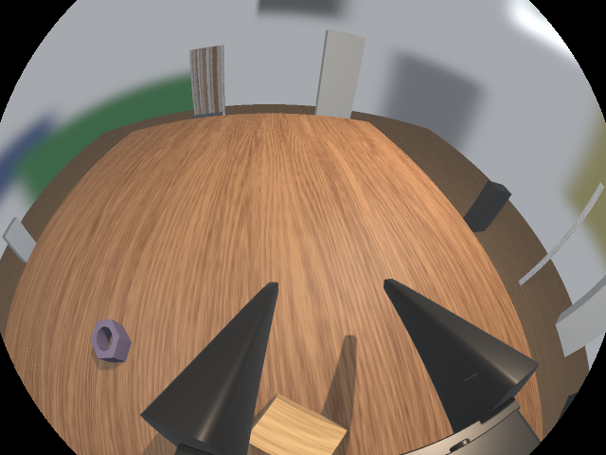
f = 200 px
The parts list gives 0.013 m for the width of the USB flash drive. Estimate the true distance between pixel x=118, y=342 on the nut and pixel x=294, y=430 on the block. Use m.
0.135
